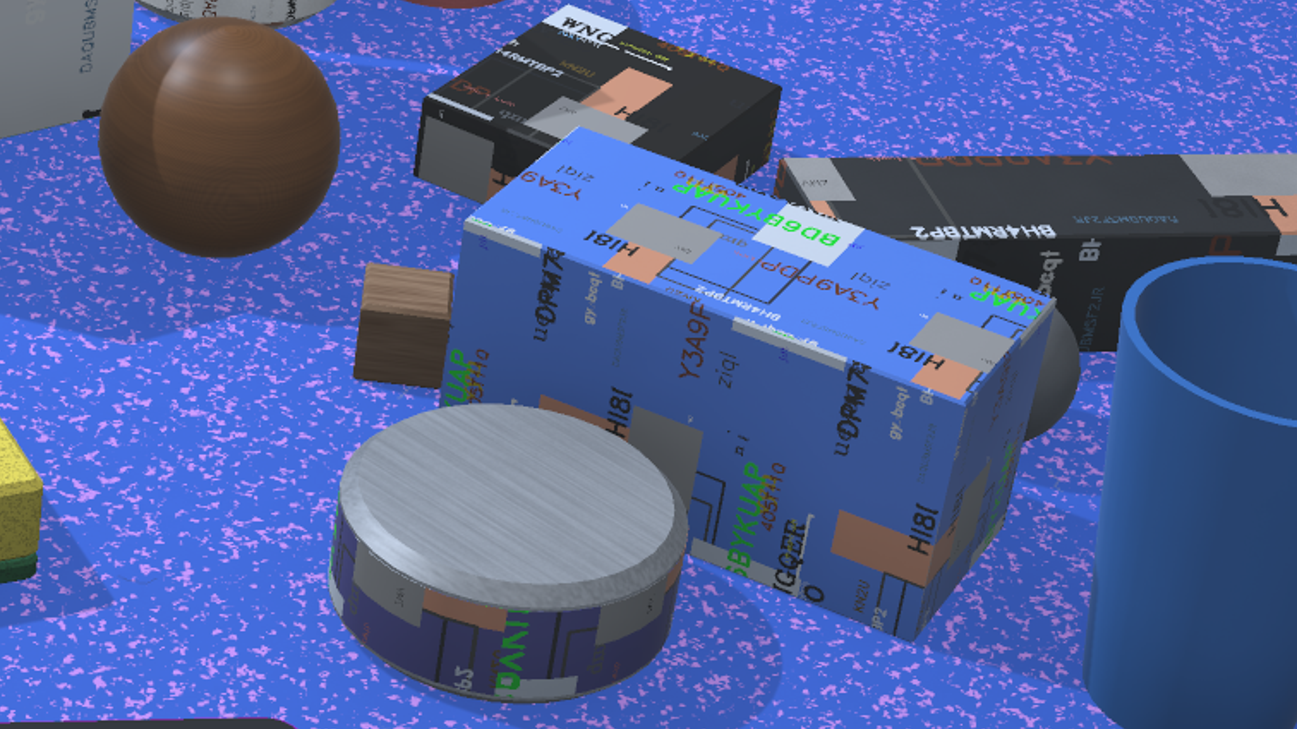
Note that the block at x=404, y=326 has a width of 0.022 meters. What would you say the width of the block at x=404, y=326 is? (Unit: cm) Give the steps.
Real size ≈ 2.2 cm (from the question)
There's nothing to calculate: the width is 2.2 cm.
